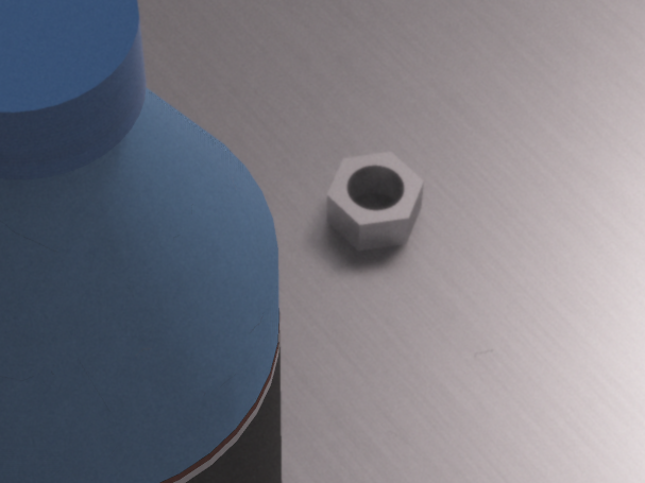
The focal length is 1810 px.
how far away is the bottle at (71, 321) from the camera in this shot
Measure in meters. 0.239
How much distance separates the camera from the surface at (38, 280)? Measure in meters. 0.236
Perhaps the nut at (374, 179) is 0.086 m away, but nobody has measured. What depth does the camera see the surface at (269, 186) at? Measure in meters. 0.421
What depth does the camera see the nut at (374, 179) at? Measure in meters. 0.416
